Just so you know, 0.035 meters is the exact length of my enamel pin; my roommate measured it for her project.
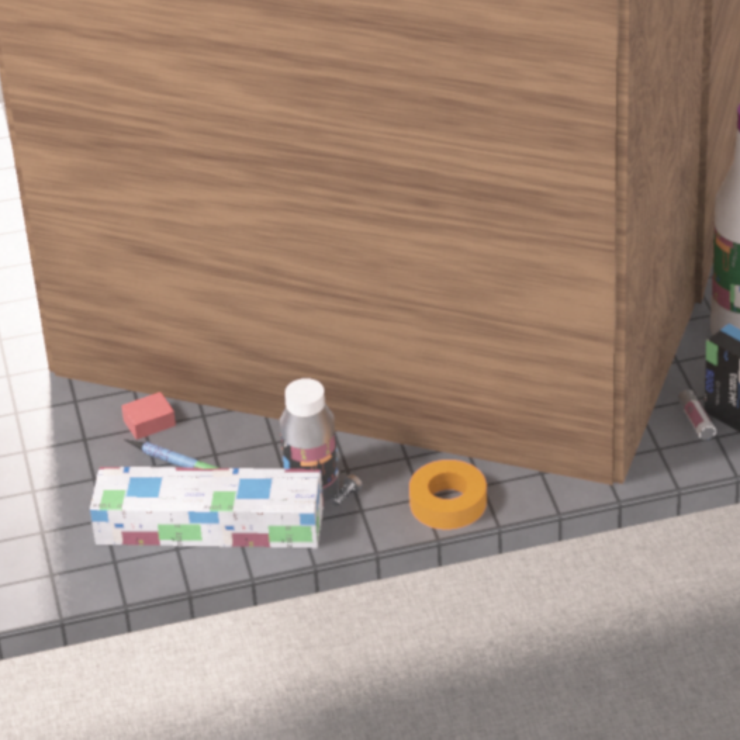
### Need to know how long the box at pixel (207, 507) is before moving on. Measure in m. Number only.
0.2

